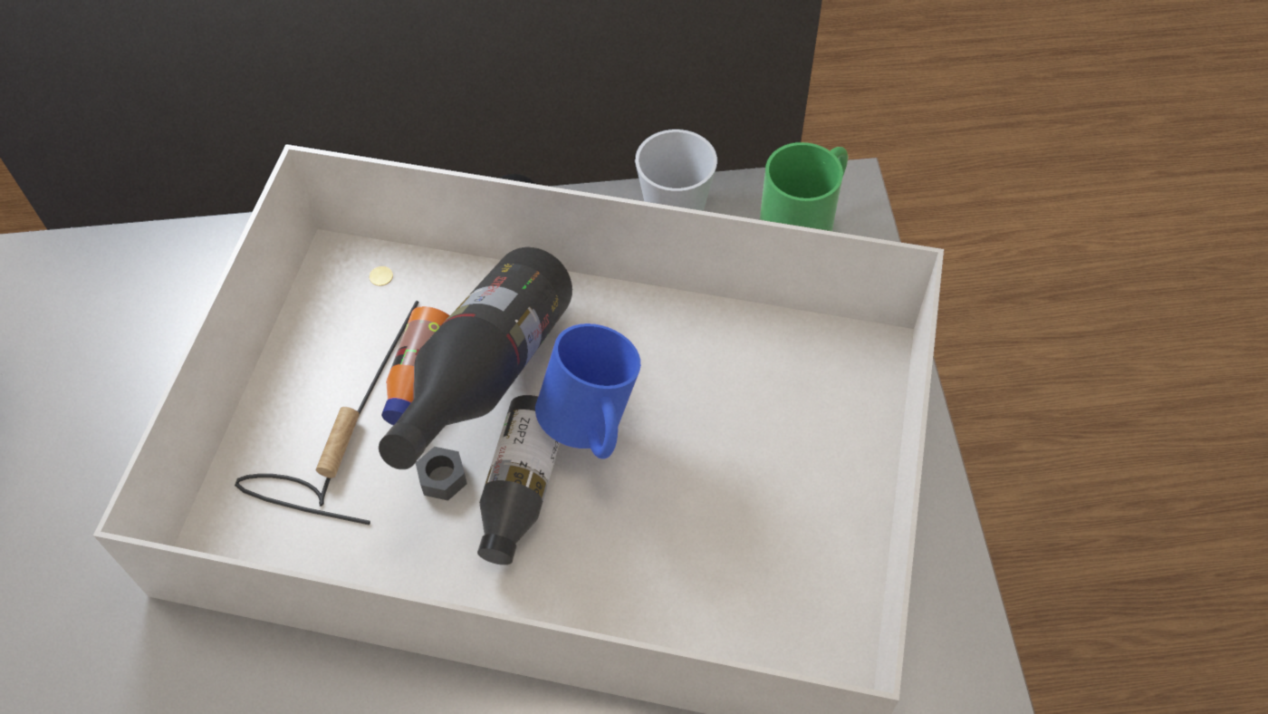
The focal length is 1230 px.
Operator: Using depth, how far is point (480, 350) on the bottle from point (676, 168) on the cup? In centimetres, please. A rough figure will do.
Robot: About 35 centimetres.
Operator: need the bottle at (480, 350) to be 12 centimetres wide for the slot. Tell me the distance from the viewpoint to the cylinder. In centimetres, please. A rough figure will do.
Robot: The cylinder sits about 107 centimetres away.
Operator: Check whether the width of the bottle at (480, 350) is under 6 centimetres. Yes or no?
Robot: No.
